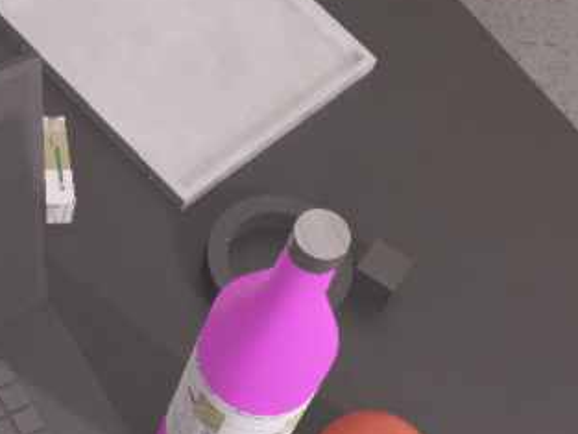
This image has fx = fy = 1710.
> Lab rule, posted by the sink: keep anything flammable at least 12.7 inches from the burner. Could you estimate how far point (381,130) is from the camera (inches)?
around 51.5 inches
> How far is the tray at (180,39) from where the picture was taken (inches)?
around 51.3 inches
